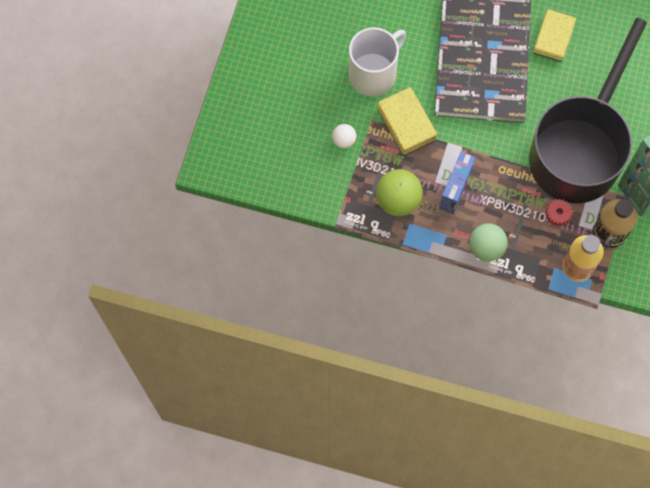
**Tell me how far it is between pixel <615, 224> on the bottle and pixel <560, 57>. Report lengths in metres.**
Close to 0.38m.

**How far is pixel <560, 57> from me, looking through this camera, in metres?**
The camera is 2.5m from pixel <560, 57>.

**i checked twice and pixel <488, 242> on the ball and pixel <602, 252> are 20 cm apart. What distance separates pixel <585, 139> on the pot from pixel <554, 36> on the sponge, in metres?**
0.21m

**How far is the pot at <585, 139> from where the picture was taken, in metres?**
That's 2.53m.

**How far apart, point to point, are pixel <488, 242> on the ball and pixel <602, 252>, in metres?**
It's 0.2m, as stated.

